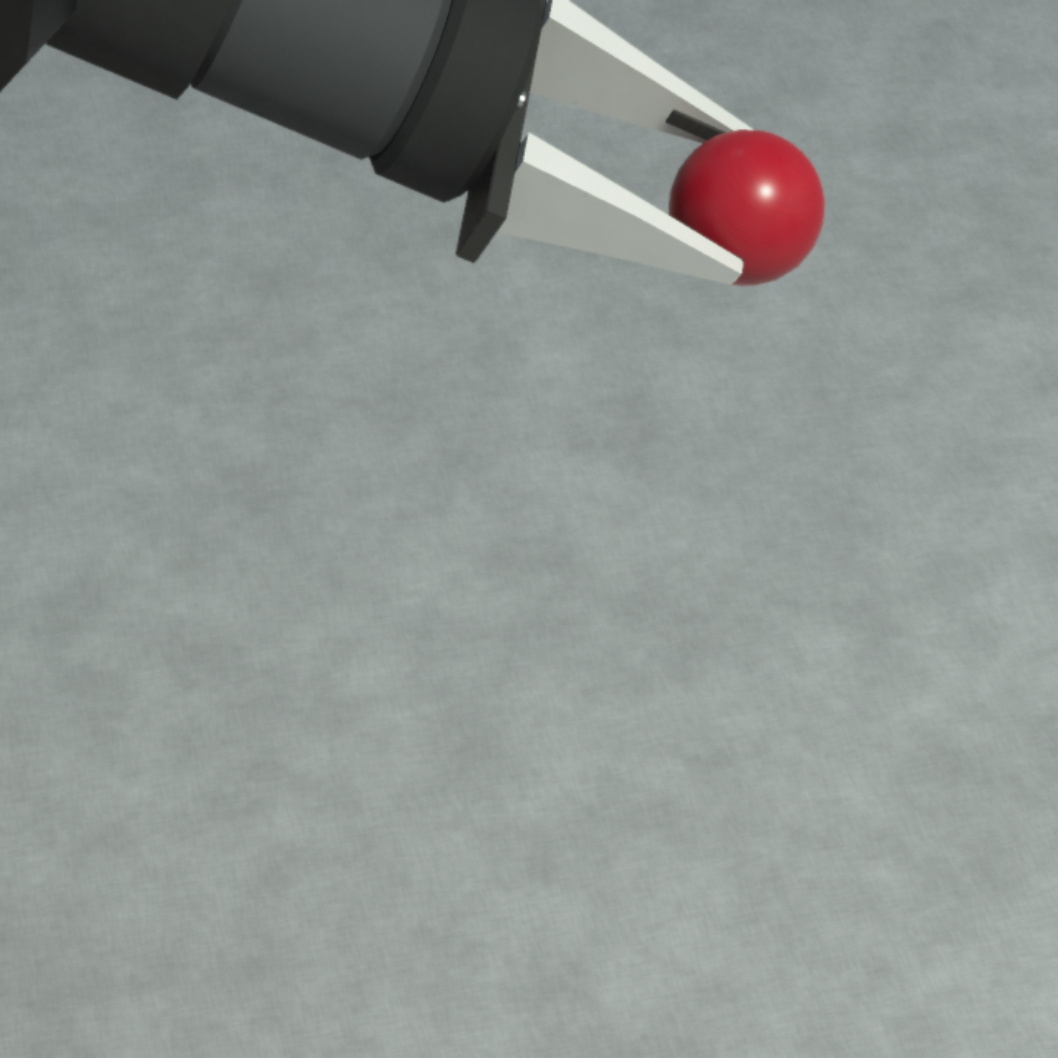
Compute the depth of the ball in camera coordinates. 79.7 cm
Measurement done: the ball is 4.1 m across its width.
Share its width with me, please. That 4.1 m doesn't fit this picture. I'd estimate 4.1 cm.
